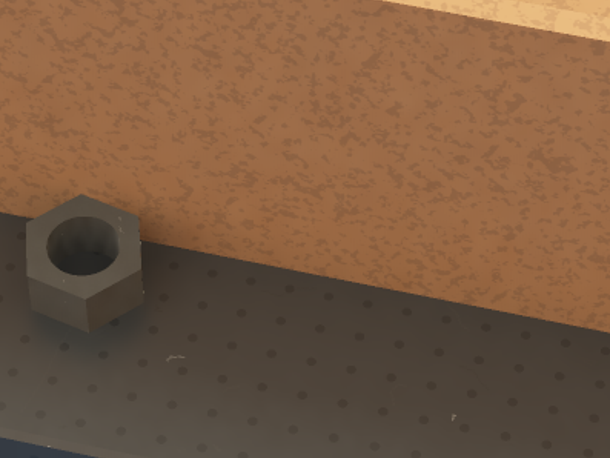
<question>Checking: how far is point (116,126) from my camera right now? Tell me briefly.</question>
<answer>Roughly 59.2 cm.</answer>
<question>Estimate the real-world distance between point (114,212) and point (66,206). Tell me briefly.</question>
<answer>Approximately 1.4 cm.</answer>
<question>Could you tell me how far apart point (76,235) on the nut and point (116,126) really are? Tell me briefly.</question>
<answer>~4.5 cm</answer>
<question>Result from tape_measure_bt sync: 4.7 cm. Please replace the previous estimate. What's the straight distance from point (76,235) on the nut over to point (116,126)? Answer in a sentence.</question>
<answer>The answer is 4.7 cm.</answer>
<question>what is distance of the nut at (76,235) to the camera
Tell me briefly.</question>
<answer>65.1 cm from the camera.</answer>
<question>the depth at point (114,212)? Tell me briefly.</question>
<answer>64.5 cm from the camera.</answer>
